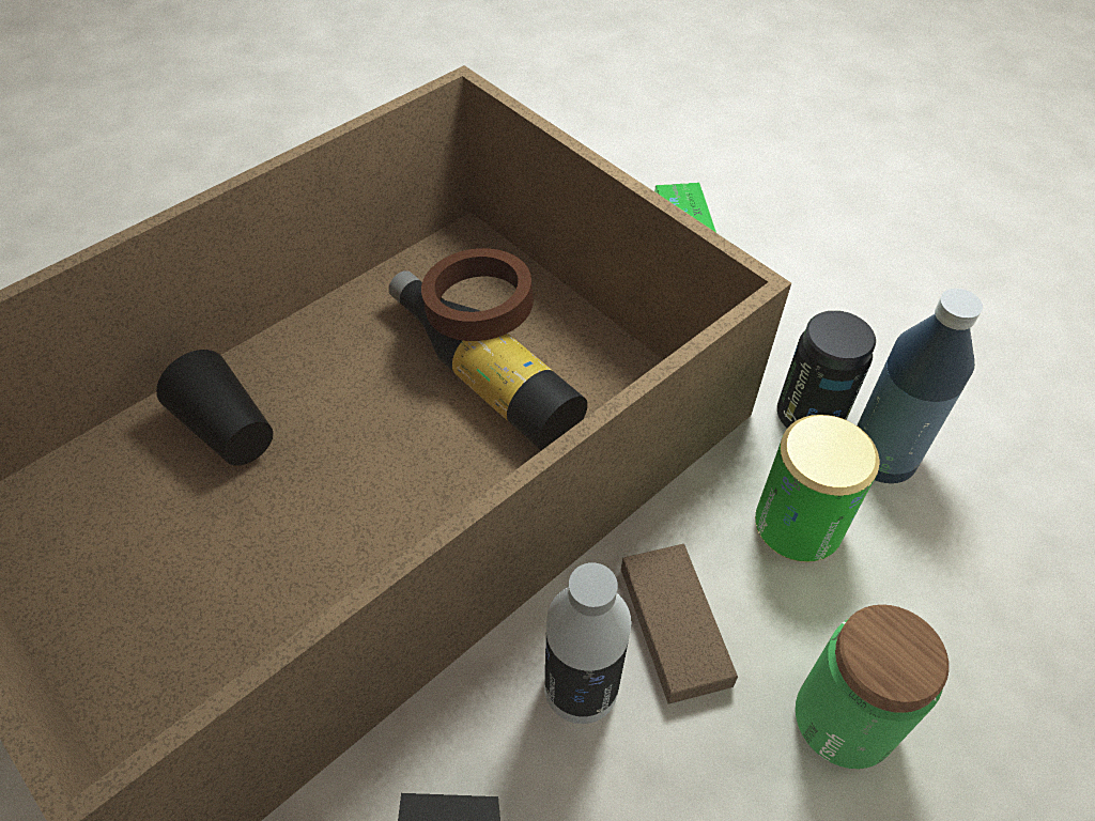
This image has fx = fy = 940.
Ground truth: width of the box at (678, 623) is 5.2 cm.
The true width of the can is 6.7 cm.
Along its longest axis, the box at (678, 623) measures 11.2 cm.
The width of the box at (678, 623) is 5.2 cm.
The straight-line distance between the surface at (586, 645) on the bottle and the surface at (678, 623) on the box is 13.9 cm.
